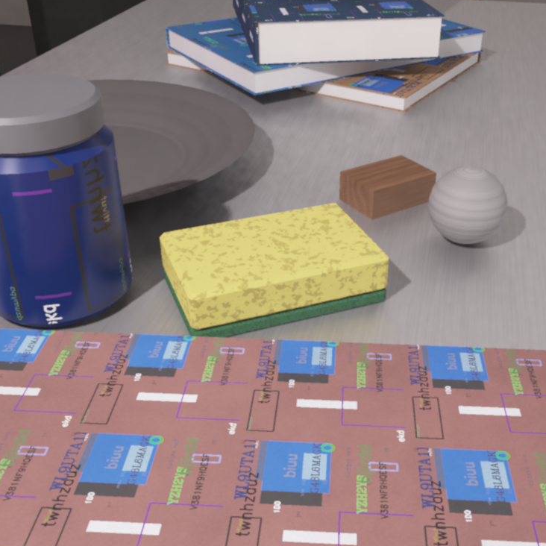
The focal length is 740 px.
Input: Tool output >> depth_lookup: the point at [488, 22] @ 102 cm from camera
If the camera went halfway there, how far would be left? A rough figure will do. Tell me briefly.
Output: That would be 51 cm.
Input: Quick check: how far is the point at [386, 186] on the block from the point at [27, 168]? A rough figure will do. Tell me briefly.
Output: I get 25 cm.
